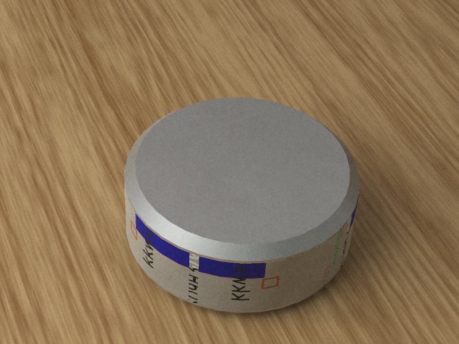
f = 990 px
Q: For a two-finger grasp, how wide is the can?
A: That'd be about 8.2 centimeters.
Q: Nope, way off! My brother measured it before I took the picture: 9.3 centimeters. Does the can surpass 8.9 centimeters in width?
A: Yes
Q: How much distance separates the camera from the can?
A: The camera is 38.9 centimeters from the can.
